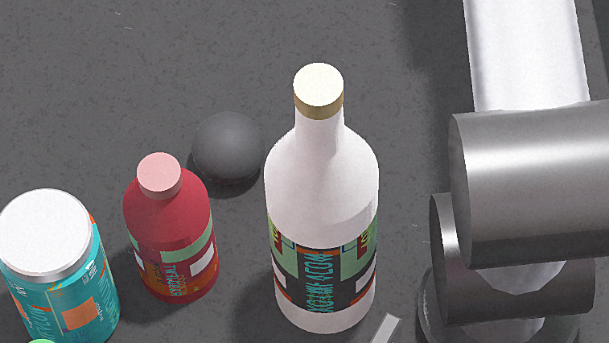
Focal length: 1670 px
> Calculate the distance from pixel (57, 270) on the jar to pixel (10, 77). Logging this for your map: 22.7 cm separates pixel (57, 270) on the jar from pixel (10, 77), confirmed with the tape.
22.7 cm
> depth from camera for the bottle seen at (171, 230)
91.5 cm
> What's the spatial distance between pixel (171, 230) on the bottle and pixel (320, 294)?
9.1 cm
